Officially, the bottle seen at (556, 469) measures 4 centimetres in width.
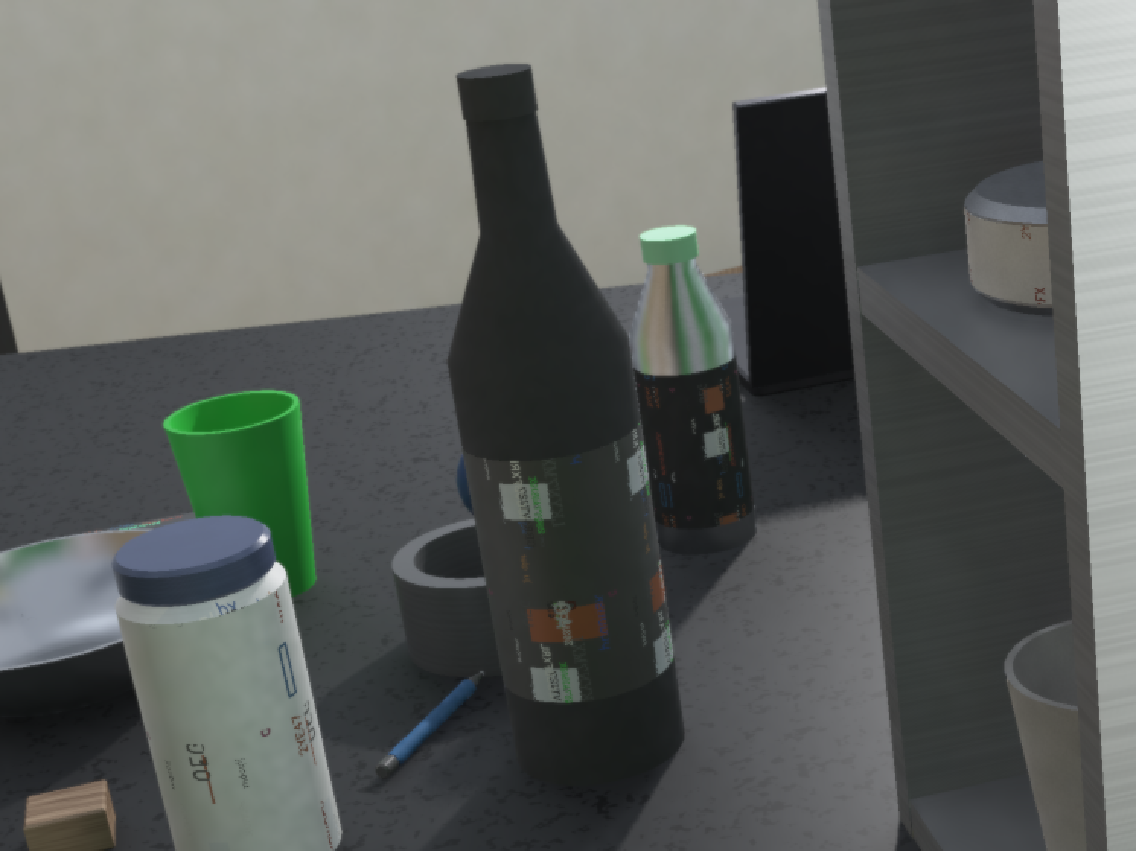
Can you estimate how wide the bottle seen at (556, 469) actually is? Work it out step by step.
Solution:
Real size = 4.0 cm (from the question)
Answer: 4.0 cm
